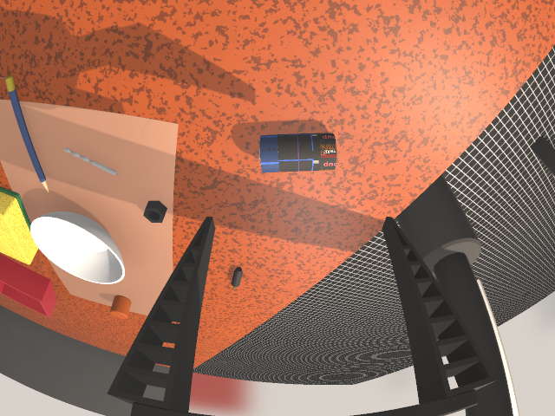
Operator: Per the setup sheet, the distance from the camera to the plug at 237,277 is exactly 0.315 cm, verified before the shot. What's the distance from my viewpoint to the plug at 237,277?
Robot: Roughly 0.315 m. The 0.315 cm figure must have the wrong number or unit.
